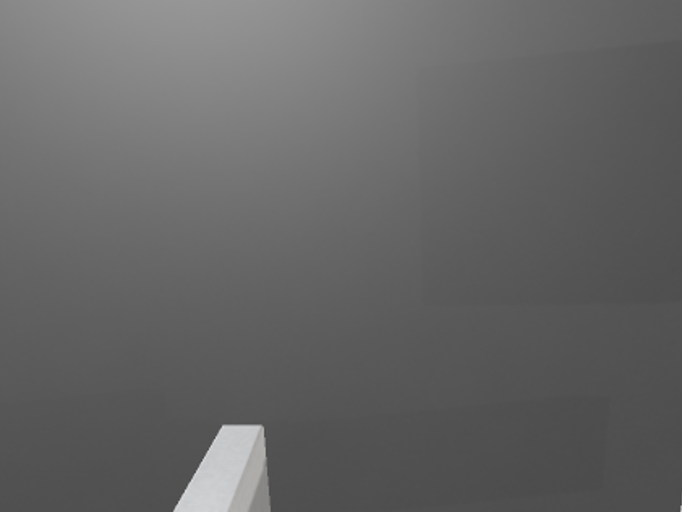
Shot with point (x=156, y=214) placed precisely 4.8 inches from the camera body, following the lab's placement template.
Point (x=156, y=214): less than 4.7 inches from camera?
No
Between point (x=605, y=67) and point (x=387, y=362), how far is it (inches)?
2.4 inches
